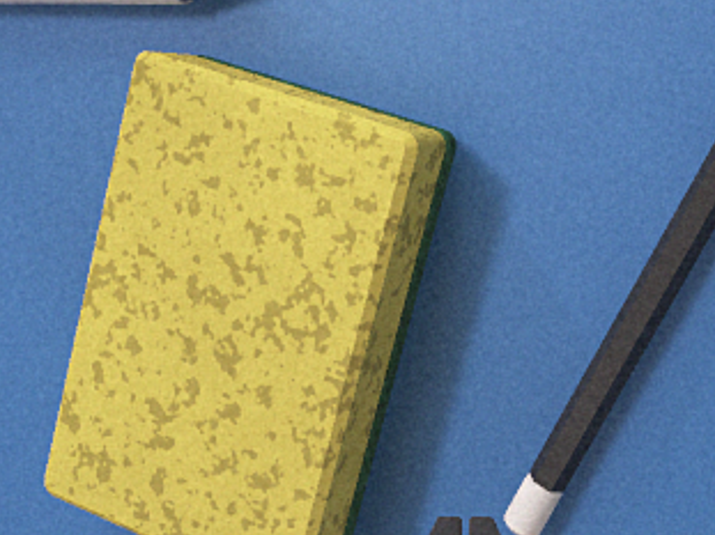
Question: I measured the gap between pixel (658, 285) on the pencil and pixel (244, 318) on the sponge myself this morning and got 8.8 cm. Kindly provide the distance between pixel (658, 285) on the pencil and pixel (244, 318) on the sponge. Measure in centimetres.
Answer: 8.8

